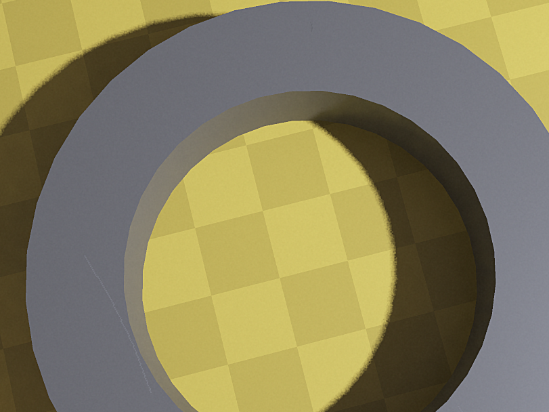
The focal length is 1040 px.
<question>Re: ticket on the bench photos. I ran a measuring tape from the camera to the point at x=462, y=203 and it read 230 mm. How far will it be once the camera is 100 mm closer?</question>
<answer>That would be 130 mm.</answer>
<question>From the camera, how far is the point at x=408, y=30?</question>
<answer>The camera is 220 mm from the point at x=408, y=30.</answer>
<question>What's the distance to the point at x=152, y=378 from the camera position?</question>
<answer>The camera is 209 mm from the point at x=152, y=378.</answer>
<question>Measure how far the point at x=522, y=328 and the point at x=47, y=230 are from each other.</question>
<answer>I get 99 mm.</answer>
